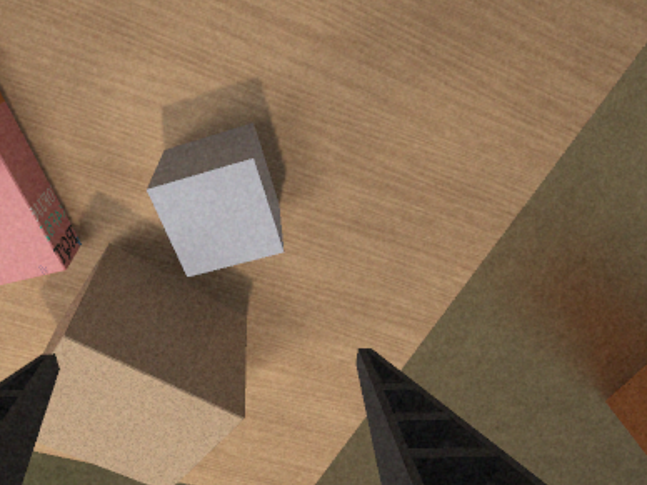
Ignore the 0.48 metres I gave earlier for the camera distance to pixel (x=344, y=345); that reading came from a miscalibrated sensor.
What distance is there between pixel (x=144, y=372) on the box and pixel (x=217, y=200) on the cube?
They're about 0.102 metres apart.
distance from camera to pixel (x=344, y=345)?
The depth is 0.383 metres.
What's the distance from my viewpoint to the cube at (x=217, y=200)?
I'd say 0.243 metres.
